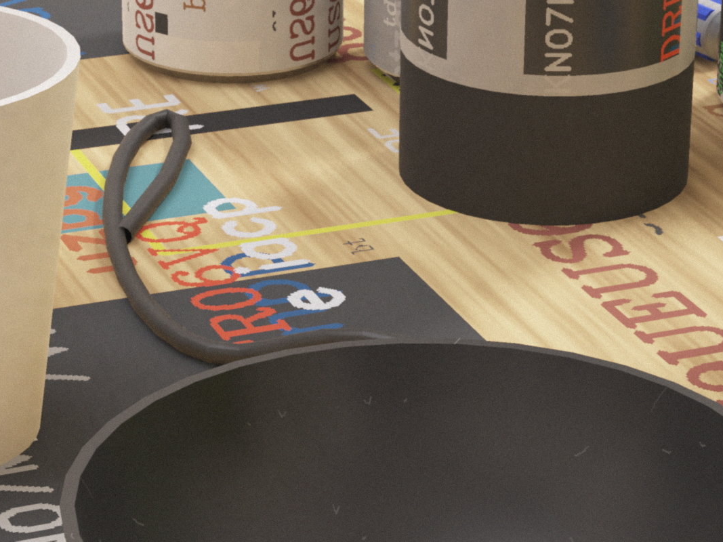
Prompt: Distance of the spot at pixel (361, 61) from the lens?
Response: Seen from the camera, the spot at pixel (361, 61) lies at a depth of 99.4 cm.

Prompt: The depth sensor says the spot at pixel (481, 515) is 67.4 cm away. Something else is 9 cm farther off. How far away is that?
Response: That would be 76.4 cm.

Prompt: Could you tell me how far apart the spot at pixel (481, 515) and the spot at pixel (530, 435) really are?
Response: The direct distance between the spot at pixel (481, 515) and the spot at pixel (530, 435) works out to 2.1 cm.

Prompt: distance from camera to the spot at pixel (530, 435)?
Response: The distance between the lens and the spot at pixel (530, 435) is 67.6 cm.

